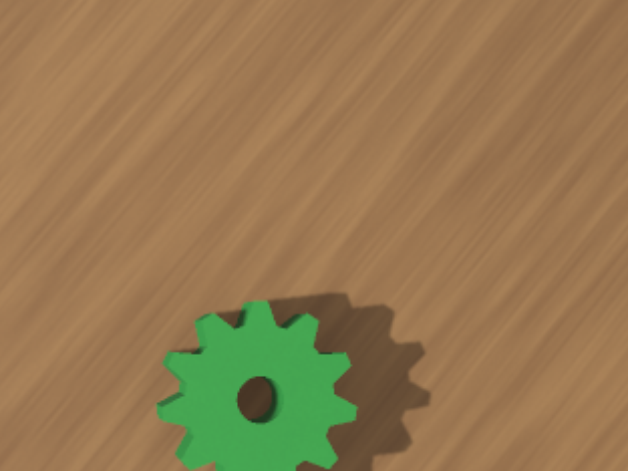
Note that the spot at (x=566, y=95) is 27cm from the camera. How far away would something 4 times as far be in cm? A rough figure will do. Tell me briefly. It works out to 108cm.
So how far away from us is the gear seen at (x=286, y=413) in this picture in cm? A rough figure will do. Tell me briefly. 24cm.
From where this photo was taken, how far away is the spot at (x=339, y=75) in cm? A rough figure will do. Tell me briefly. The camera is 26cm from the spot at (x=339, y=75).
